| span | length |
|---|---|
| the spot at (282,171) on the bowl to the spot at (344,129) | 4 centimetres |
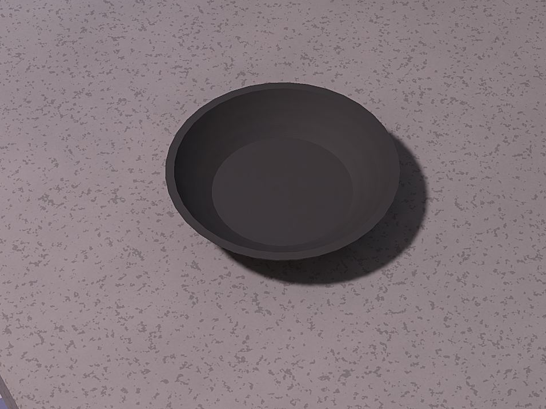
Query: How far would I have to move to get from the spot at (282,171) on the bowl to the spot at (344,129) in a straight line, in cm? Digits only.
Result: 4
